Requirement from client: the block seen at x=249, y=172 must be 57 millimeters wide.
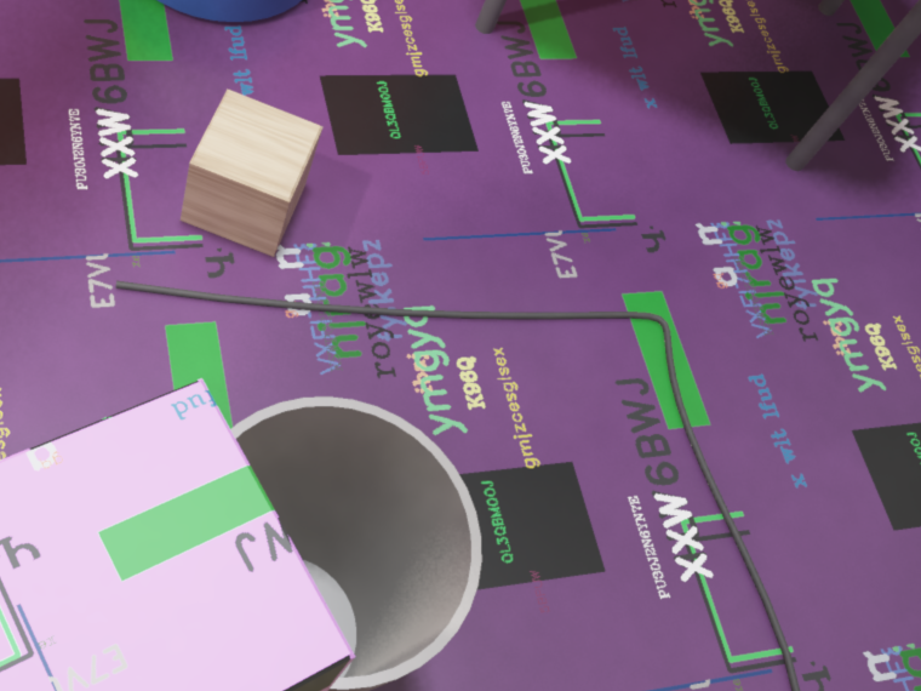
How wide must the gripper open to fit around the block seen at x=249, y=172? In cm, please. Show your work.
Depth ≈ 47.5 cm
Edge pixels: (196, 151), (301, 193)
Size in pixels = sqrt((301 - 196)^2 + (193 - 151)^2) = 113 px
Focal length ≈ 1220 px
Actual size = depth * size in pixels / focal length = 47.5 * 113 / 1220 = 4.4 cm
